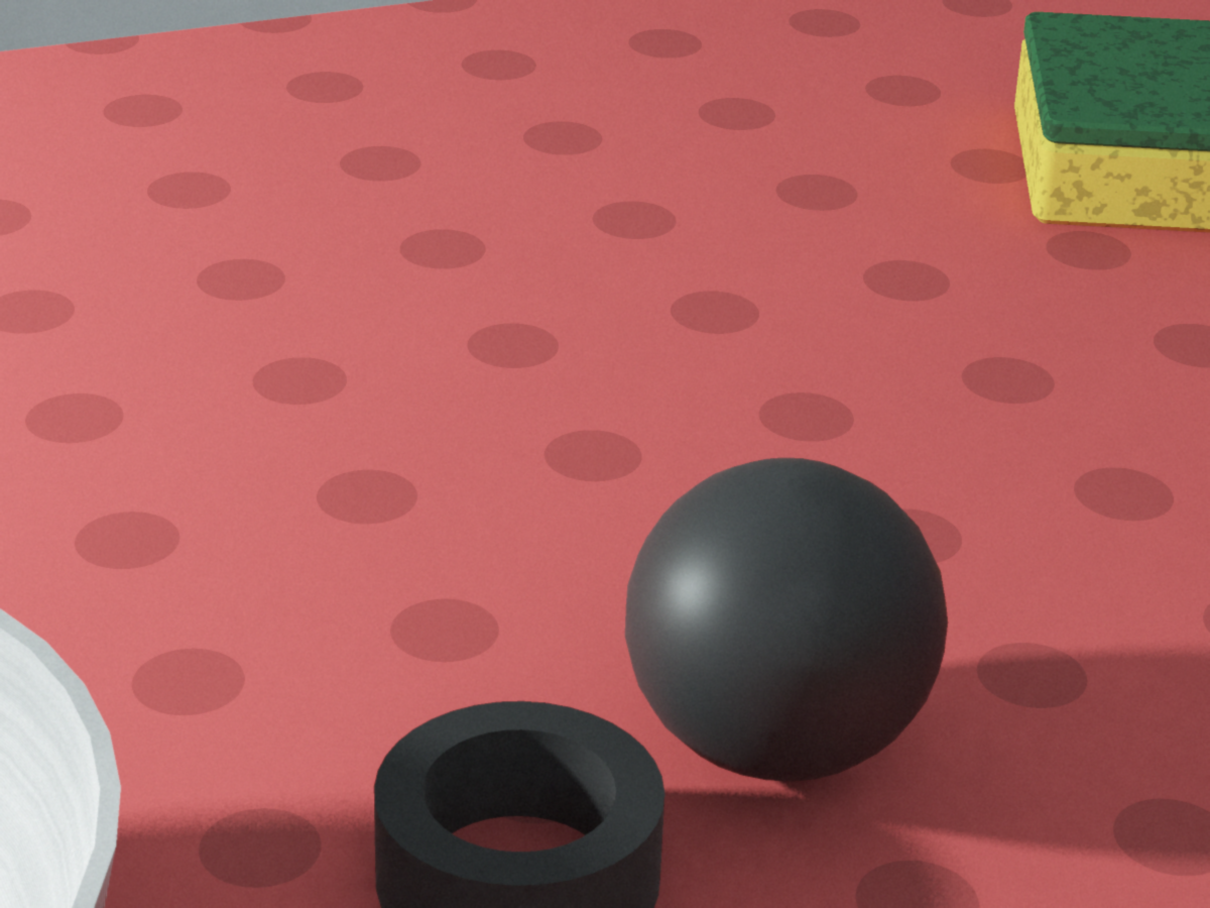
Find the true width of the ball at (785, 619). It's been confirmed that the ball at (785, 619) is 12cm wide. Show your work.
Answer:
Physical size = 12.0 cm (given)
No estimate is needed, so the answer is 12.0 cm.
